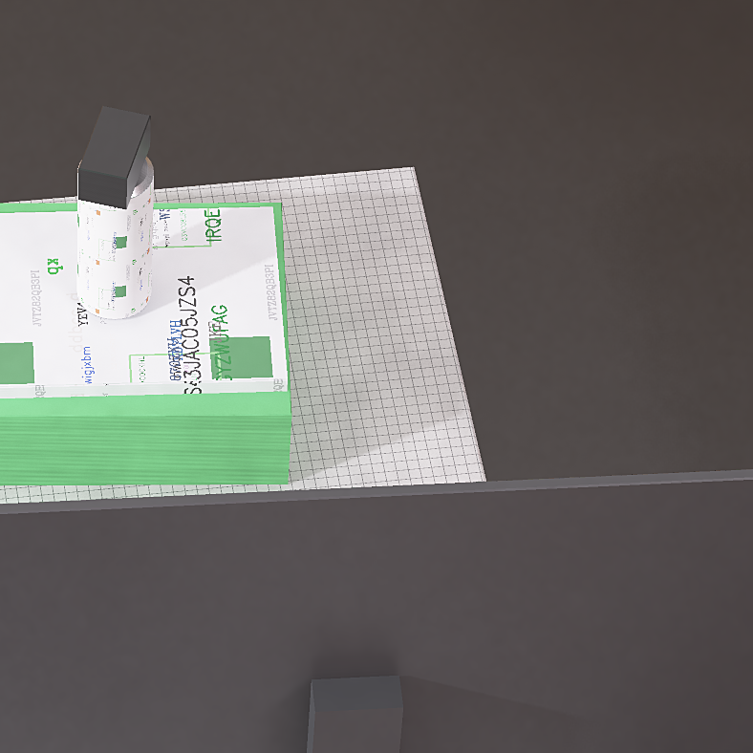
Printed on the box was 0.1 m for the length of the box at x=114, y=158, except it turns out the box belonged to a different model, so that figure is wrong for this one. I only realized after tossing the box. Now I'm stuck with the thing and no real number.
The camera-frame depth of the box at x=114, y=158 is 3.32 m.
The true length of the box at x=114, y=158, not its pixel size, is 0.07 m.
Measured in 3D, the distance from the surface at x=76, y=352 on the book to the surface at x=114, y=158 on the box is 0.17 m.
